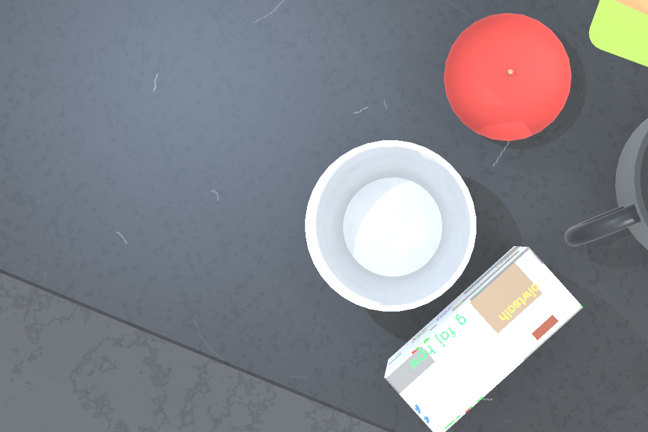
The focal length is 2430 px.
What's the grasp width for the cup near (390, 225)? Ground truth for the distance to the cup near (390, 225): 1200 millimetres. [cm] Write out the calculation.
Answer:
Distance = 120.0 cm (given)
Endpoints: (305, 225), (476, 225)
Apparent size = 476 - 305 = 171 px
Real size = distance · apparent size / focal length = 120.0 · 171 / 2430 = 8.4 cm
